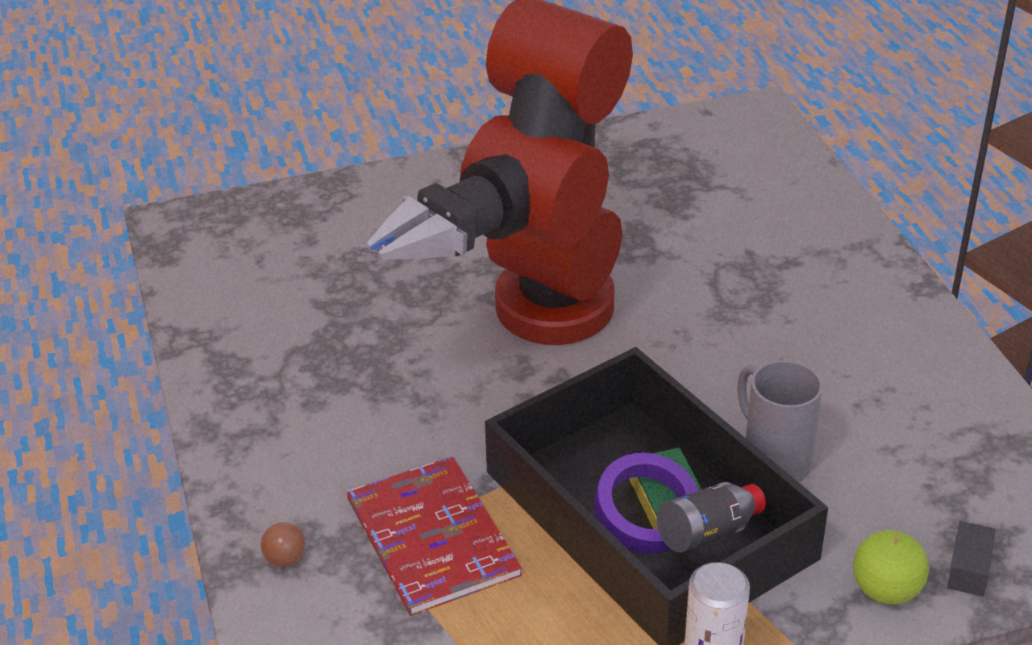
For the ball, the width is 4 centimeters.
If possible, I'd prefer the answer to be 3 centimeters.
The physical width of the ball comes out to 4 centimeters.
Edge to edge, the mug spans 8 centimeters.
